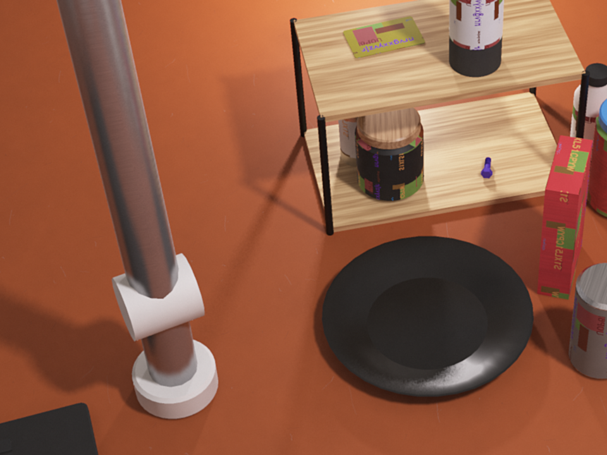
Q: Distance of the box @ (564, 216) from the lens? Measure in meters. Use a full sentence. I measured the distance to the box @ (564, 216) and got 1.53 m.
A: Along the camera's viewing axis, the box @ (564, 216) is 1.53 m out.
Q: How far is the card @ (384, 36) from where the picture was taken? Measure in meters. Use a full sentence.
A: The card @ (384, 36) is at a depth of 1.68 m.
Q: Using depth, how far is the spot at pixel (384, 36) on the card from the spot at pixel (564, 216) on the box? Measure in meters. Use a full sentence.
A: The Euclidean distance from the spot at pixel (384, 36) on the card to the spot at pixel (564, 216) on the box measures 0.32 m.
